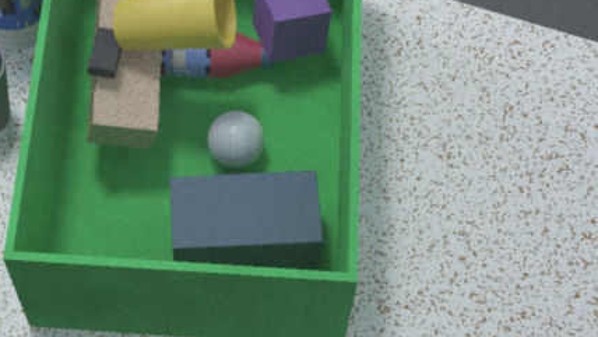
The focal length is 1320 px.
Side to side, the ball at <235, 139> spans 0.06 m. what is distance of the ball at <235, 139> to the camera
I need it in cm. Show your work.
Actual span = 6.0 cm (given)
Edge pixels: (208, 139), (263, 139)
Span in the image = 263 − 208 = 55 px
Distance from the camera = focal length × actual span ÷ span in the image = 1320 × 6.0 ÷ 55 = 144.0 cm
